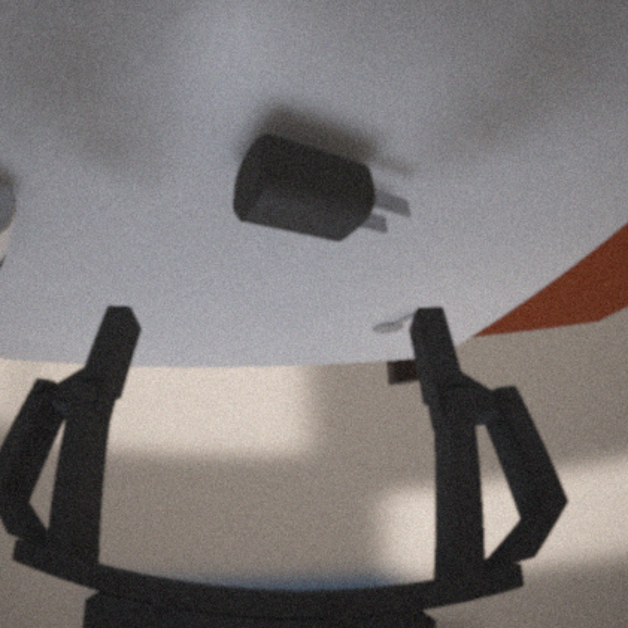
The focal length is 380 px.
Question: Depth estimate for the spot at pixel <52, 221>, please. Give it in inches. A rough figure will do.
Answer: The camera sees the spot at pixel <52, 221> at a depth of 5 inches.

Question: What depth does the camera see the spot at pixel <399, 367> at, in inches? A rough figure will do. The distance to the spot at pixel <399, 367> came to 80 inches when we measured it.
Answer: The z-distance from the camera to the spot at pixel <399, 367> is 80 inches.

